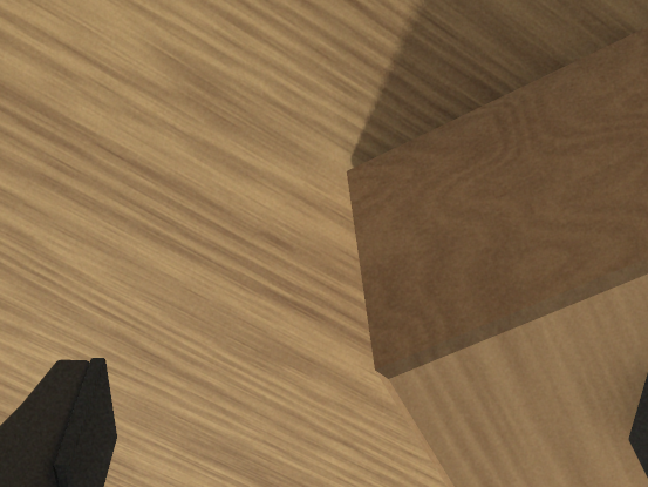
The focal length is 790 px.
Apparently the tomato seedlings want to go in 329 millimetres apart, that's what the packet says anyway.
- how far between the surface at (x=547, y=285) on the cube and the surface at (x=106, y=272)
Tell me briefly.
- Looks like 98 millimetres.
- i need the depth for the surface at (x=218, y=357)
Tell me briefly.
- It's about 175 millimetres away.
